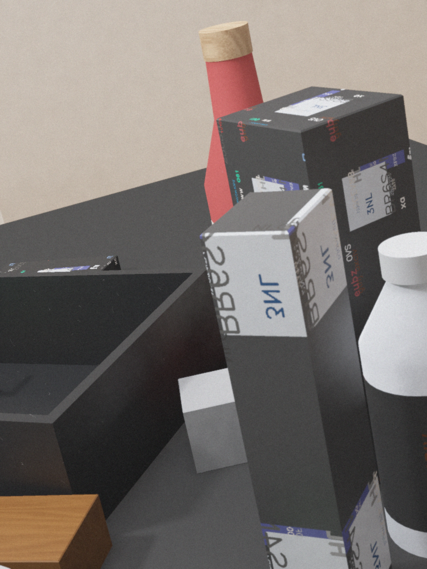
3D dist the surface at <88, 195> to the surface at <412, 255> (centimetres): 347
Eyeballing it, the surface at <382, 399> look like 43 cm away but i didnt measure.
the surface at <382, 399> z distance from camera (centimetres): 47
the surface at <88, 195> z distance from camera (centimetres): 385
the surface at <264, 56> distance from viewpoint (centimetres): 394
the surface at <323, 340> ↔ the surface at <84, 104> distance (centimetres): 346
